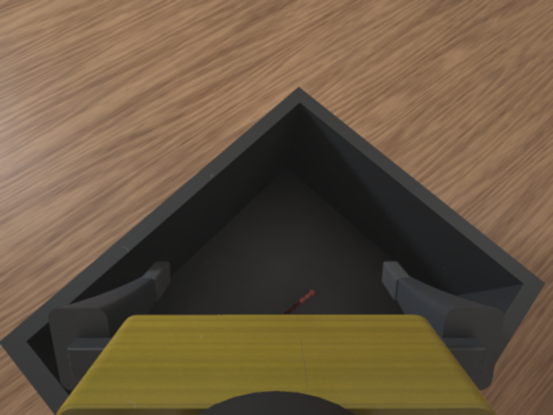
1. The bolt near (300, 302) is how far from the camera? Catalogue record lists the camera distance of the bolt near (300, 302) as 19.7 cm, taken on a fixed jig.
19.7 cm
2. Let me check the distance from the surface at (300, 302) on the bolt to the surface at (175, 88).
17.6 cm
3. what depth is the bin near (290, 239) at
21.3 cm
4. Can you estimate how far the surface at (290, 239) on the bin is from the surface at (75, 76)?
19.8 cm
